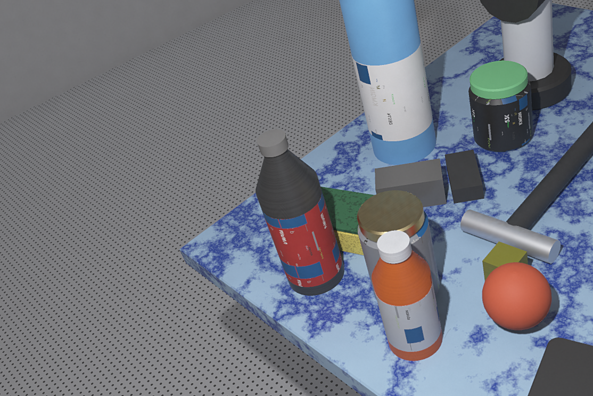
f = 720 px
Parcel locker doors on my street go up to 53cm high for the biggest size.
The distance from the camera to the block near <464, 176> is 88cm.
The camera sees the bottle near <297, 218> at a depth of 75cm.
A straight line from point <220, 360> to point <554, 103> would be 106cm long.
